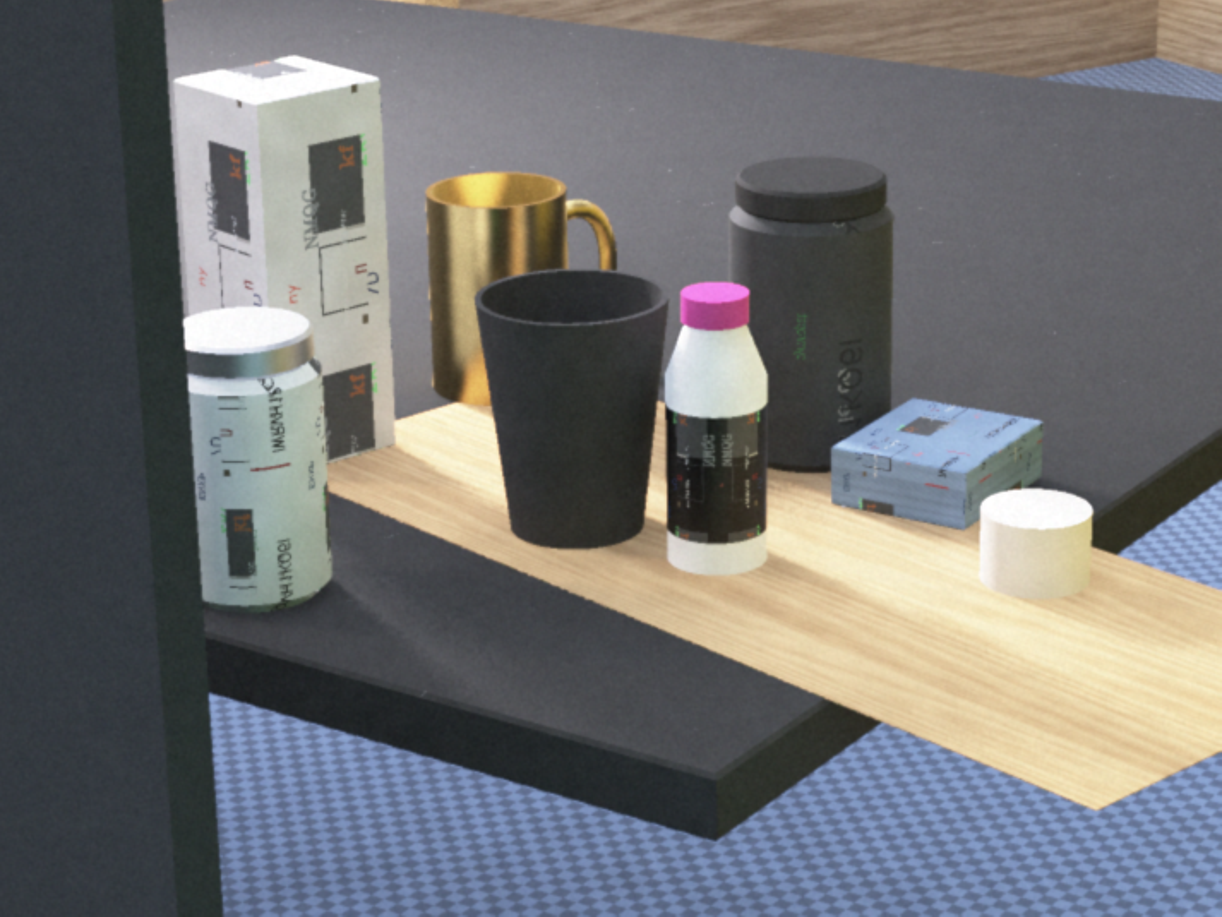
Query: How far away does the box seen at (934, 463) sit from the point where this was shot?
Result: 4.7 feet.
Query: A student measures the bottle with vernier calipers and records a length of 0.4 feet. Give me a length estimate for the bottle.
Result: 0.4 feet.
